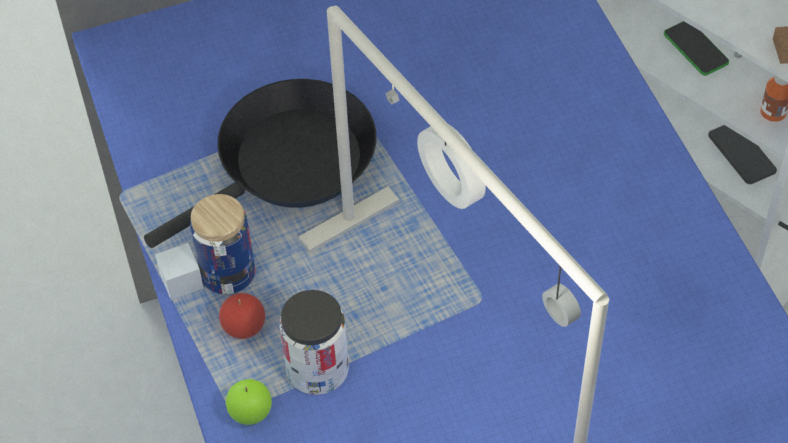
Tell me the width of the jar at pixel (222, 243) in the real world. About 0.08 m
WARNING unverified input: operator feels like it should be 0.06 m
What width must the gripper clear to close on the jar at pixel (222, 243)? About 0.08 m
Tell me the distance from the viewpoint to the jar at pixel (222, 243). About 2.18 m
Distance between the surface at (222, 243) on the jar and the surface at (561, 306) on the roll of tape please About 0.56 m
